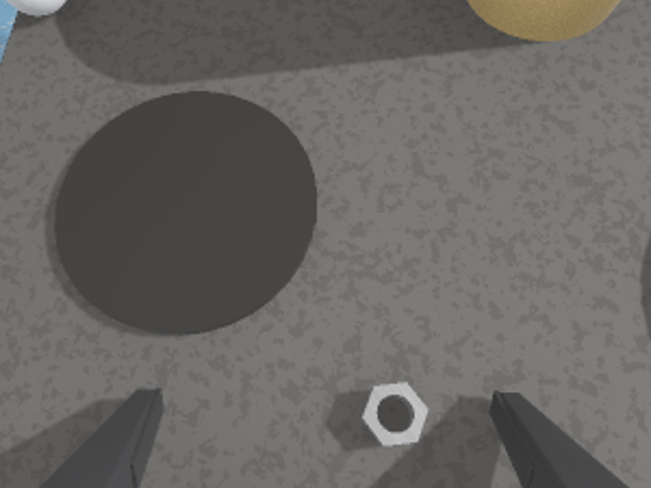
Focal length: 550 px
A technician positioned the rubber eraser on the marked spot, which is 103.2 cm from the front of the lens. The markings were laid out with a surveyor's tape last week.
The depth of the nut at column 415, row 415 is 15.4 cm.
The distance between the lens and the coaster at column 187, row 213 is 18 cm.
